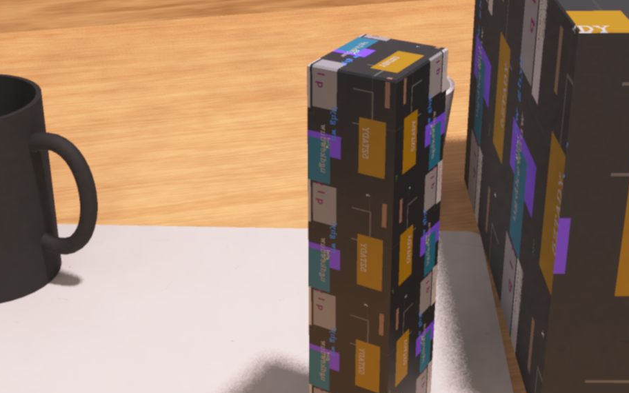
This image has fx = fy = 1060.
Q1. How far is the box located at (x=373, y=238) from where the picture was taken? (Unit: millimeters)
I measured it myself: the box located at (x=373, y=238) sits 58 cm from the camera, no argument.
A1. 580 mm

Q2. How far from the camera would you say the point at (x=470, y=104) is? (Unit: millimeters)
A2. 970 mm

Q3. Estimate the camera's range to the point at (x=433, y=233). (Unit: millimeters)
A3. 624 mm

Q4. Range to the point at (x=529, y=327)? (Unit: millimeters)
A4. 704 mm

